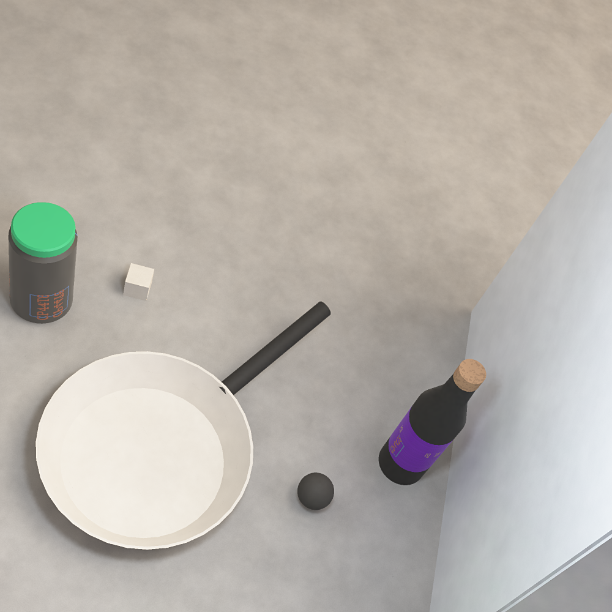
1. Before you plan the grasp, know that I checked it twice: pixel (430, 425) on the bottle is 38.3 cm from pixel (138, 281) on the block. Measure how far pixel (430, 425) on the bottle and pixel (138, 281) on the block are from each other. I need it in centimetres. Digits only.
38.3
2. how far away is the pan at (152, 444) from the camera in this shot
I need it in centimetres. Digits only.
103.2
